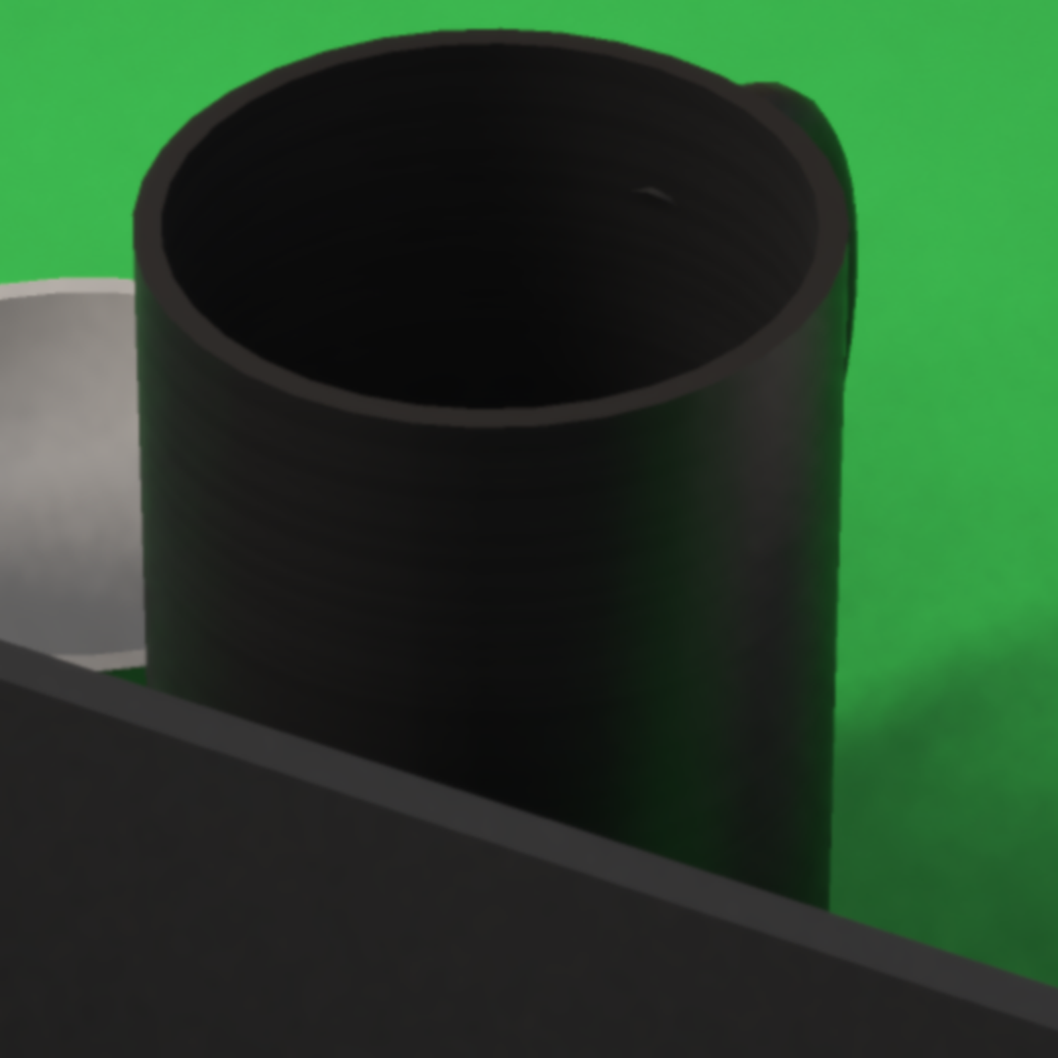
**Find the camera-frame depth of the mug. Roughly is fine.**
~32 in.

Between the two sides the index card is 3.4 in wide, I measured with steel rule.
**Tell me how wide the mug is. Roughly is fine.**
~3 in.

